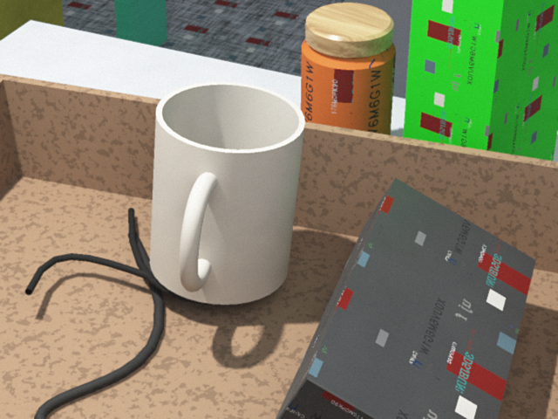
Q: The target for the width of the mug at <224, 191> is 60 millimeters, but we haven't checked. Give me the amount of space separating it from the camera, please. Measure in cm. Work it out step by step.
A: Actual size ≈ 7.9 cm
Endpoints: (153, 185), (296, 201)
Size in the image = √((296 - 153)² + (201 - 185)²) = 144 px
Focal length ≈ 1250 px
Distance from the camera = focal length · actual size / size in the image = 1250 · 7.9 / 144 = 68.6 cm
